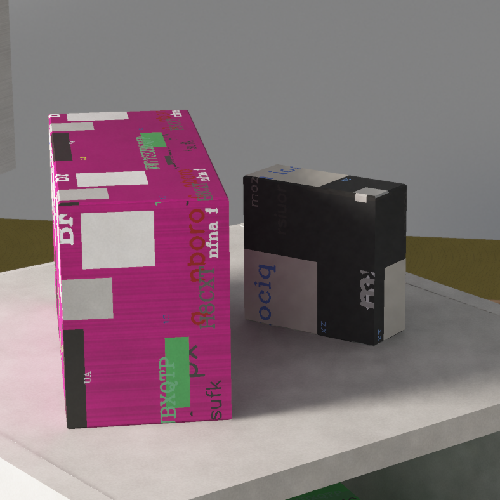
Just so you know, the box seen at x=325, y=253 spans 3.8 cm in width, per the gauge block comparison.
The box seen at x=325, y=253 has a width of 3.8 cm.
